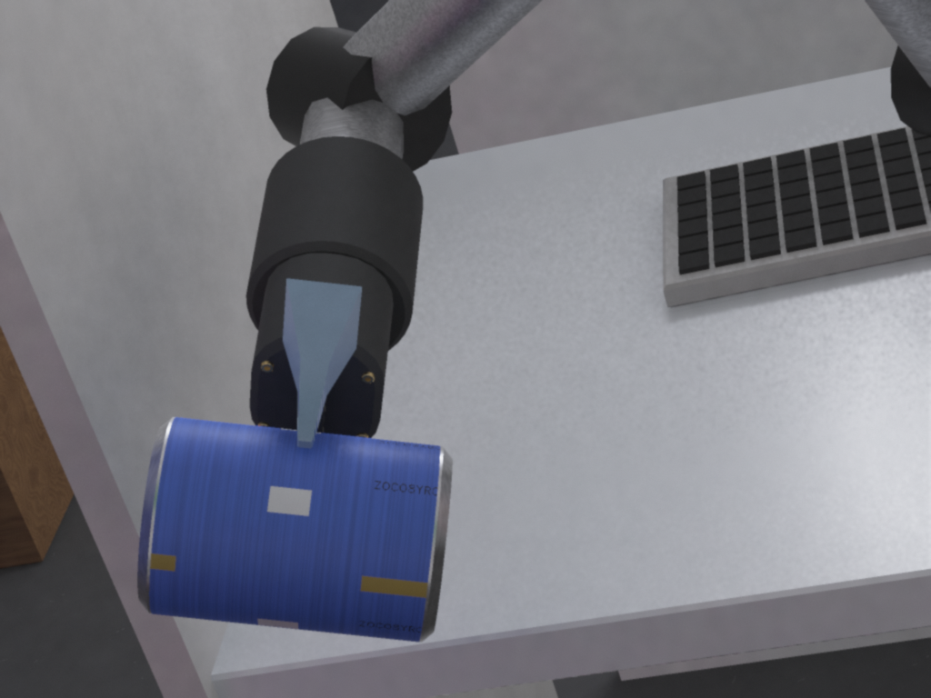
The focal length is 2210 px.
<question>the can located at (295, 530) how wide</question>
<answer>67 millimeters.</answer>
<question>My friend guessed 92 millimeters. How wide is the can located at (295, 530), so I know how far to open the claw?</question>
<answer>67 millimeters.</answer>
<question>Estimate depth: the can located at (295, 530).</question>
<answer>794 millimeters.</answer>
